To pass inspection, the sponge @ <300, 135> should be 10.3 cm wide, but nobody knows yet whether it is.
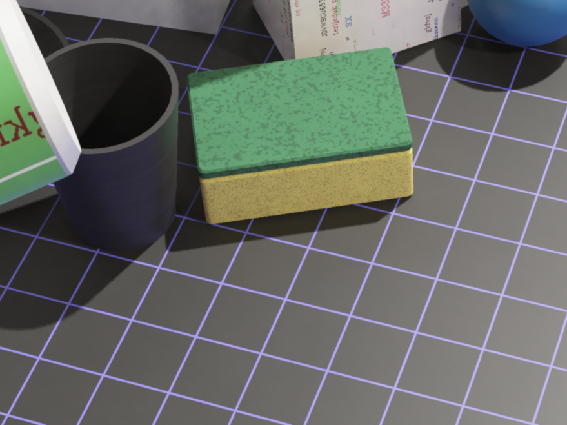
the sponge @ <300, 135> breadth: 10.2 cm.
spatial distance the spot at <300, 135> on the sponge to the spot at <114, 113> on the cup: 9.1 cm.
